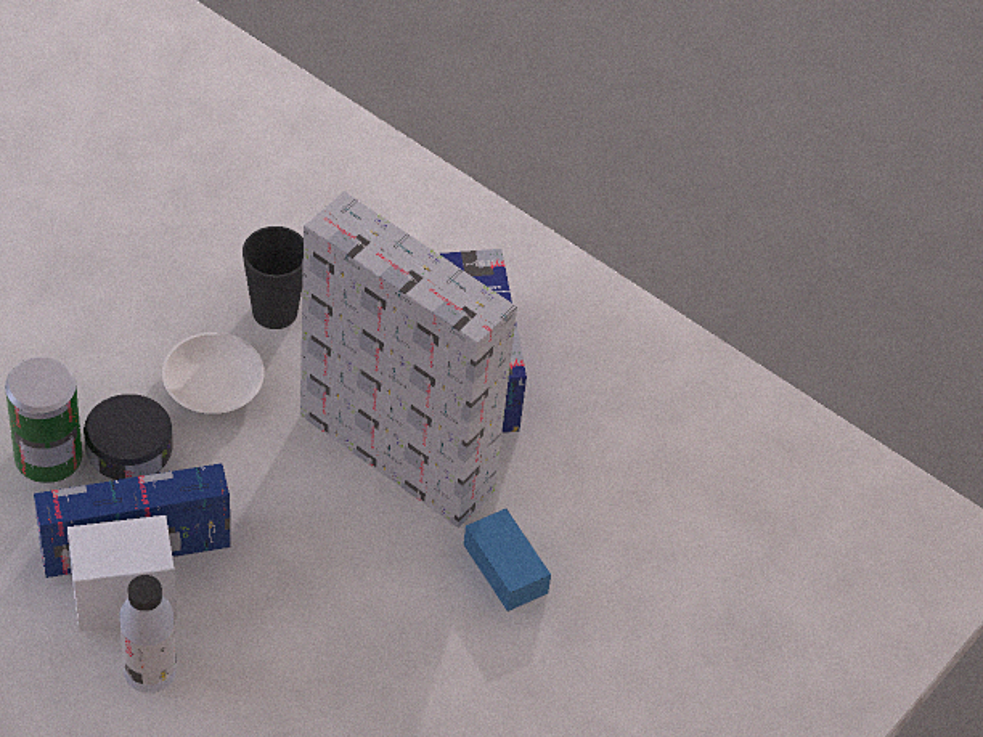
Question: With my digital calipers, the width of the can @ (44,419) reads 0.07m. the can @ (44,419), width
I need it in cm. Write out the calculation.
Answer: True span = 7.0 cm (from the question)
There's nothing to calculate: the width is 7.0 cm.
